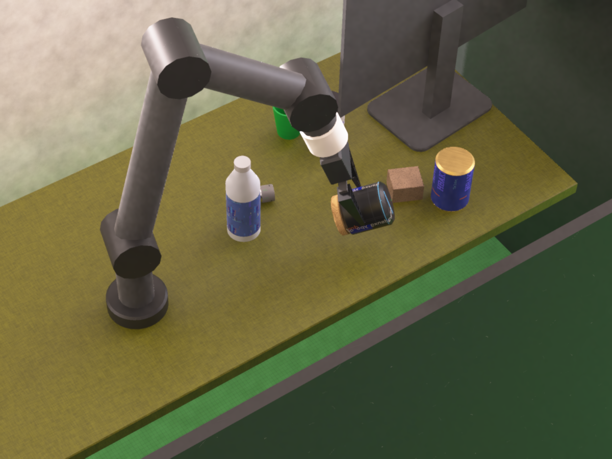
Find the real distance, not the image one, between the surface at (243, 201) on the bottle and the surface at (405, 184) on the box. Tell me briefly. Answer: Looks like 34 cm.
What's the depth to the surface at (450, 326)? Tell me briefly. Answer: Around 197 cm.
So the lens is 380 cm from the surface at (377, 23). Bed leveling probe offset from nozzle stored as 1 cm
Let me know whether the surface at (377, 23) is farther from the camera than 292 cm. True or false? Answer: True.
